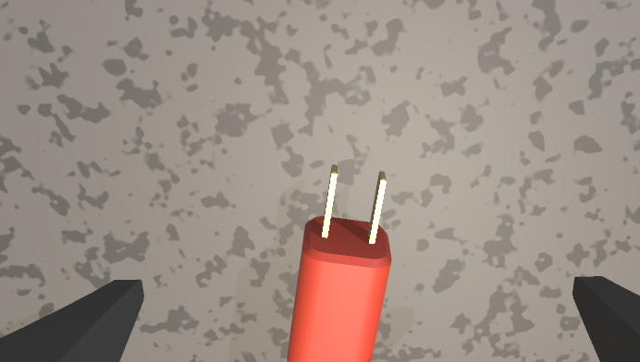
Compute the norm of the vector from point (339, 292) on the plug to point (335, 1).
About 74 millimetres
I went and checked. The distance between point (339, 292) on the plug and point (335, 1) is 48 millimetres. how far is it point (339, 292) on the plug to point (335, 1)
48 millimetres
